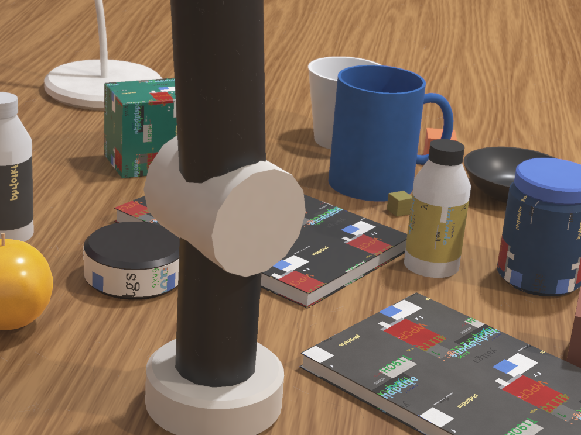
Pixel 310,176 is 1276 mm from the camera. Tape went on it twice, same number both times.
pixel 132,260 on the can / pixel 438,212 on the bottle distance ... 267 mm.
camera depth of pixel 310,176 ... 1276 mm.
